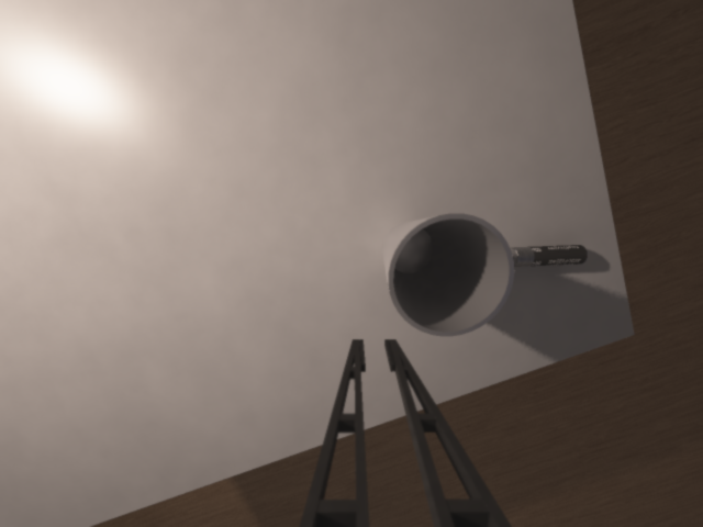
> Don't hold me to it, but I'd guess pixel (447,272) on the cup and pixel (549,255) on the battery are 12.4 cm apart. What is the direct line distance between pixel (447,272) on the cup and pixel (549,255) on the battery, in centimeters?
About 10.5 cm.
